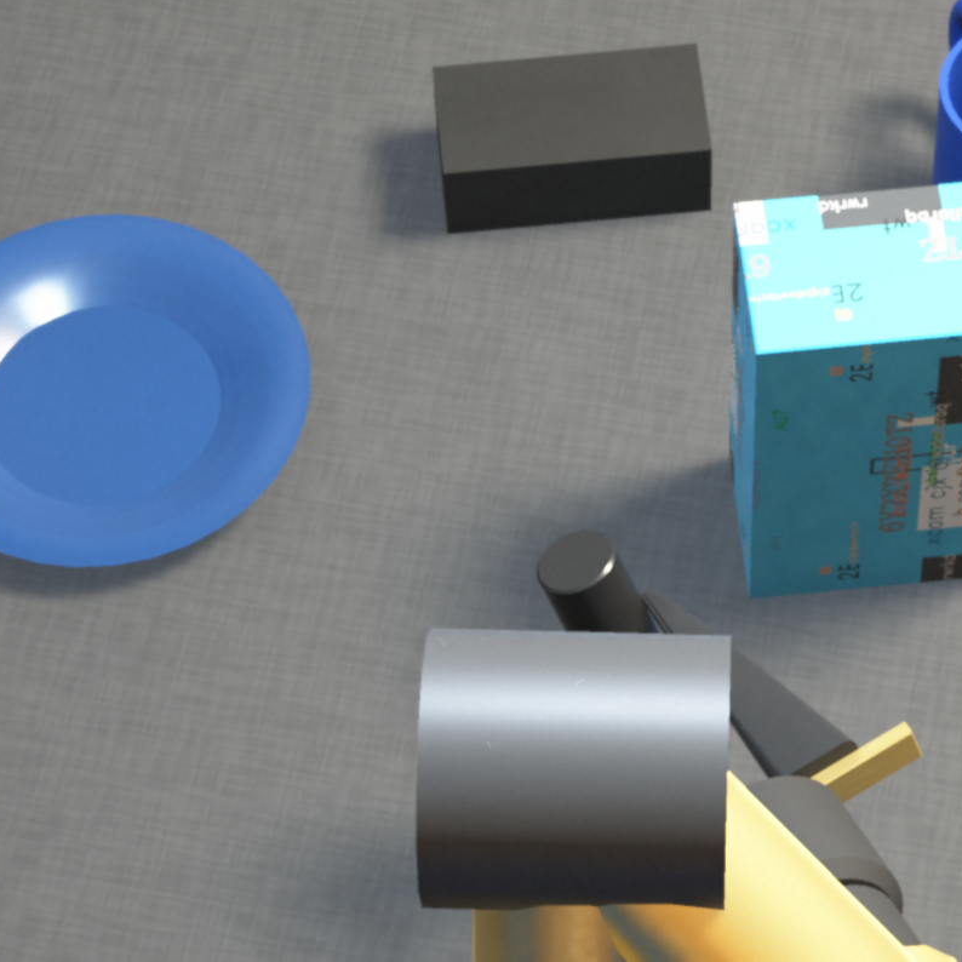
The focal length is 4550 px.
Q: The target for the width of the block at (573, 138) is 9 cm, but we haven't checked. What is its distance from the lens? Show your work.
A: Actual size ≈ 6.7 cm
Endpoints: (566, 54), (581, 221)
Size in the image = √((581 - 566)² + (221 - 54)²) = 168 px
Distance = focal length × actual size / size in the image = 4550 × 6.7 / 168 = 181.5 cm
